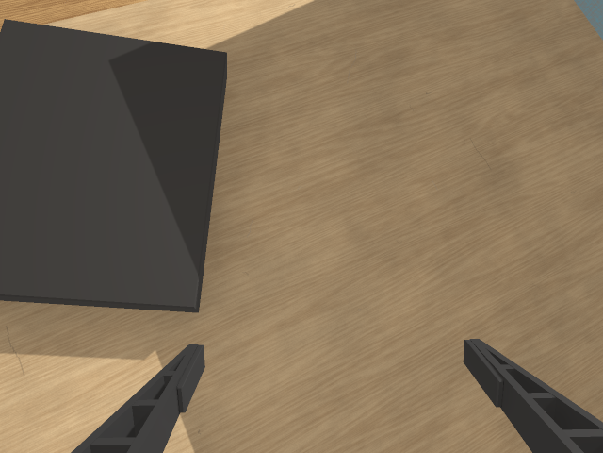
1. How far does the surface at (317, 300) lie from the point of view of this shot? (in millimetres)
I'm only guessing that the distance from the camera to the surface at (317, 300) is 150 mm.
The surface at (317, 300) sits 273 mm from the camera.
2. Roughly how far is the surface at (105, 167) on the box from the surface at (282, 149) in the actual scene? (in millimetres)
Measured in 3D, the distance from the surface at (105, 167) on the box to the surface at (282, 149) is 118 mm.
